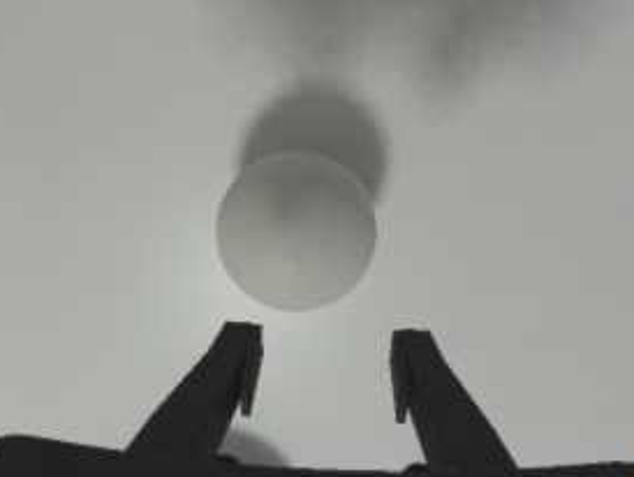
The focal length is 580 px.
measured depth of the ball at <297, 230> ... 205 mm.
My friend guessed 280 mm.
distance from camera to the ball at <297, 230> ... 205 mm.
